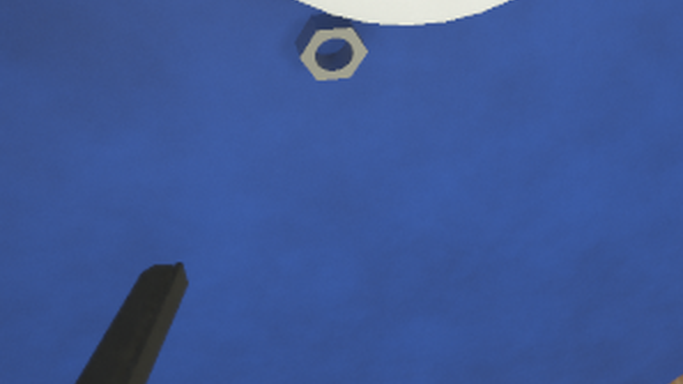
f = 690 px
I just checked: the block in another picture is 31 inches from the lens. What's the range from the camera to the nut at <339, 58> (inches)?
12 inches.

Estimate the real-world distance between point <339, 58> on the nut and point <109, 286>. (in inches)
7 inches.

